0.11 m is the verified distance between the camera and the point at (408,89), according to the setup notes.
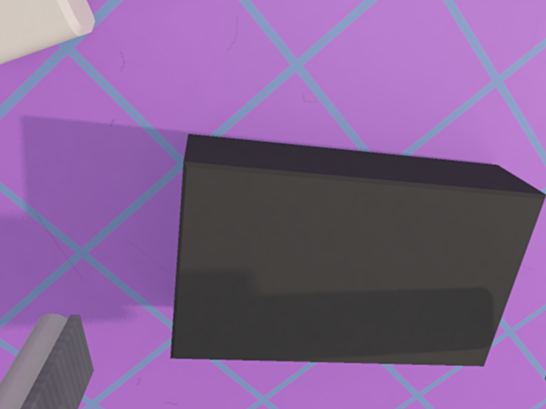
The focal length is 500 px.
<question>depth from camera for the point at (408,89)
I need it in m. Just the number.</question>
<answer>0.11</answer>
